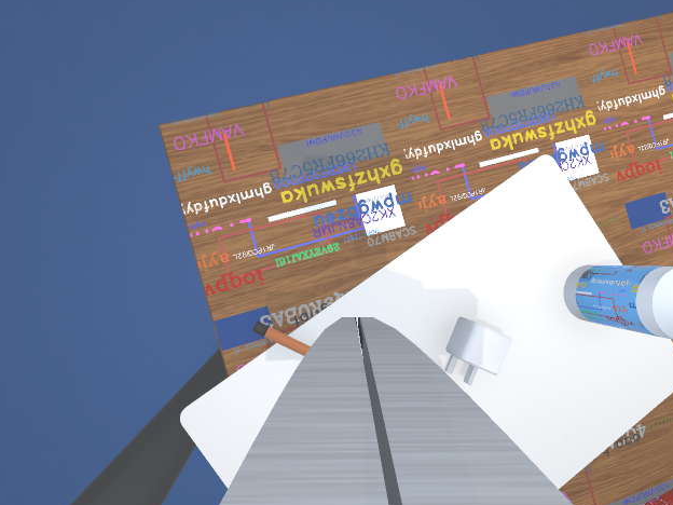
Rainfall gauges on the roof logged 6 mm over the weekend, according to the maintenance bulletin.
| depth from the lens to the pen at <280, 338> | 294 mm. |
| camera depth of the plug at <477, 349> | 286 mm. |
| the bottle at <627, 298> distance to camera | 271 mm. |
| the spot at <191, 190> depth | 301 mm. |
